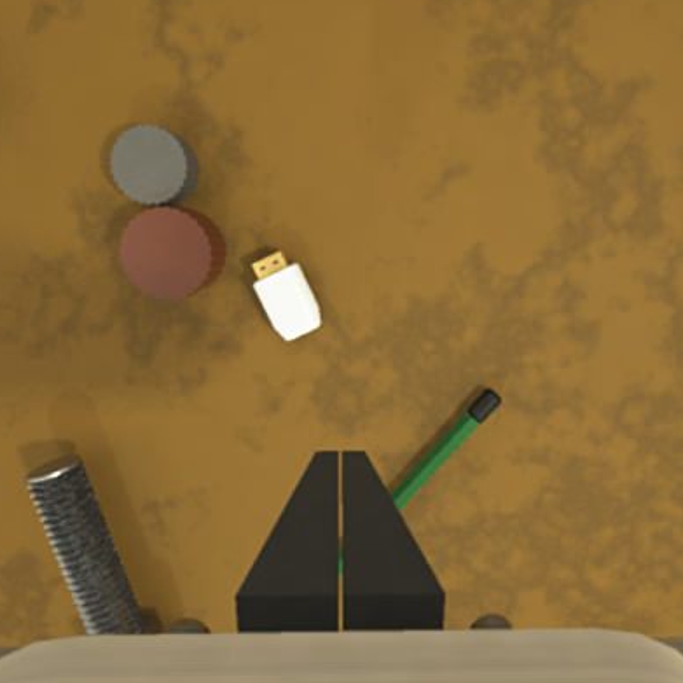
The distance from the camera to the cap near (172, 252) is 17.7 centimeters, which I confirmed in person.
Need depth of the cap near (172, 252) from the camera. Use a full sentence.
The distance from the camera to the cap near (172, 252) is 17.7 centimeters.

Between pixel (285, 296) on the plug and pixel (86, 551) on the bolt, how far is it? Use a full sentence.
In the real scene, pixel (86, 551) on the bolt and pixel (285, 296) on the plug are separated by 11.9 centimeters, point to point.

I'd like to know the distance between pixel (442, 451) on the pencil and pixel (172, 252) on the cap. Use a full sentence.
Taking depth into account, pixel (442, 451) on the pencil and pixel (172, 252) on the cap are 12.1 centimeters apart.

